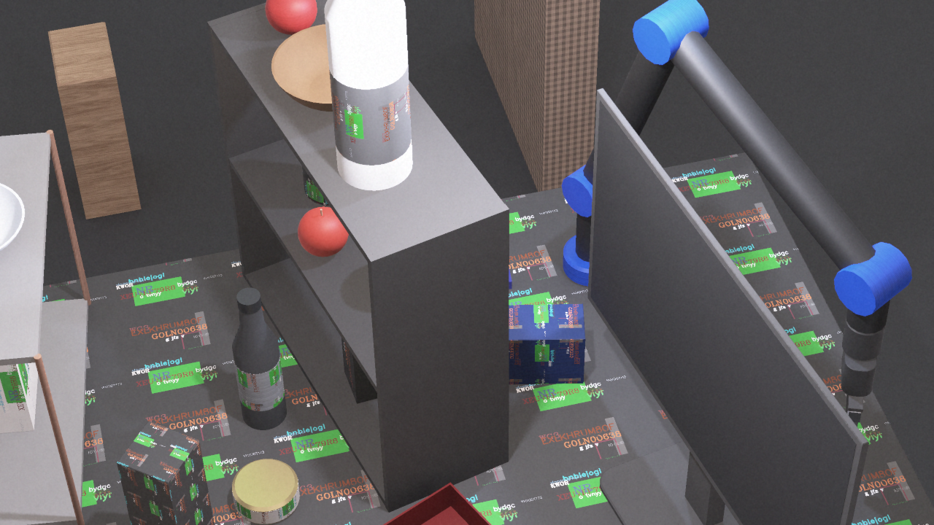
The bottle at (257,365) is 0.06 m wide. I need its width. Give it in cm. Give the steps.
True size = 6.0 cm, as given
So the width is 6.0 cm.
